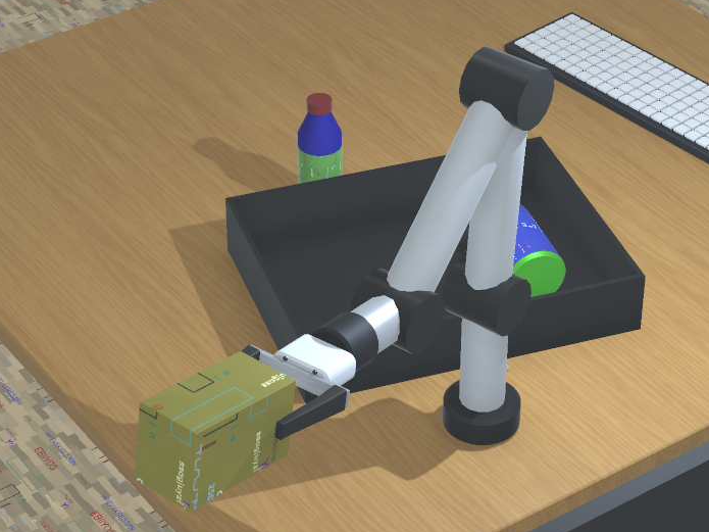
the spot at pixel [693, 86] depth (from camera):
2.9 metres
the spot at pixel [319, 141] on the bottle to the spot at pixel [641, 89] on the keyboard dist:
0.5 metres
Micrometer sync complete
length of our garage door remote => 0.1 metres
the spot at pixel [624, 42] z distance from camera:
3 metres
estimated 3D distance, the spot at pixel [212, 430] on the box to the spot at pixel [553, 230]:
0.9 metres
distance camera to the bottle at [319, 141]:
2.7 metres
